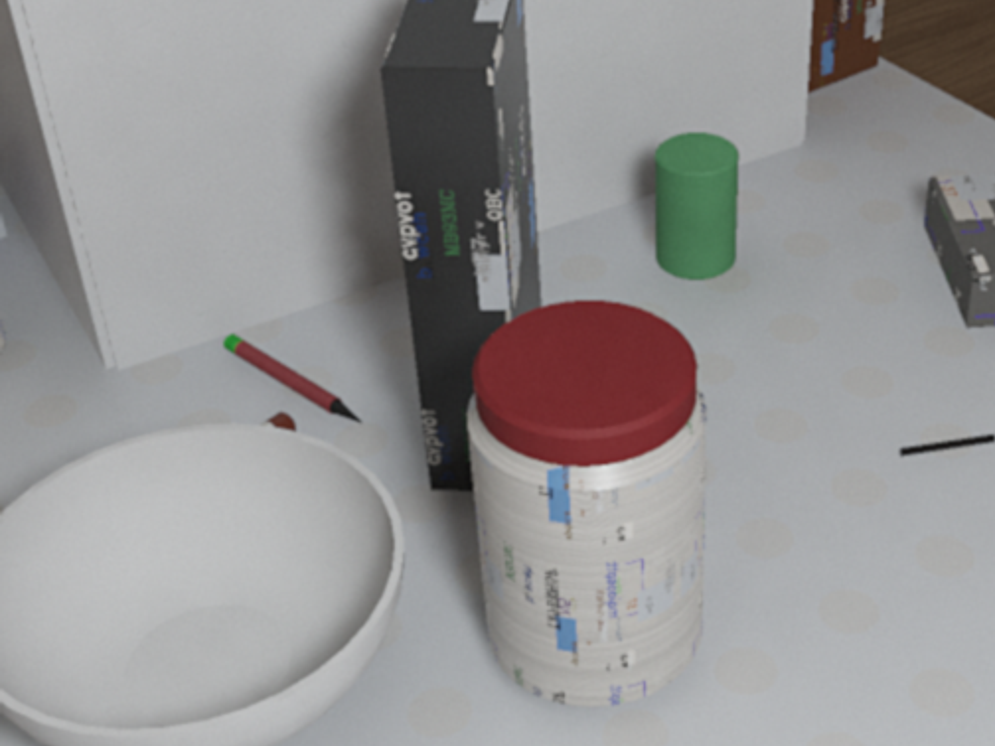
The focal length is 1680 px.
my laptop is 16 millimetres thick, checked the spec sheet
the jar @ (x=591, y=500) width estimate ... 73 millimetres
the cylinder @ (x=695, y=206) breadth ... 37 millimetres
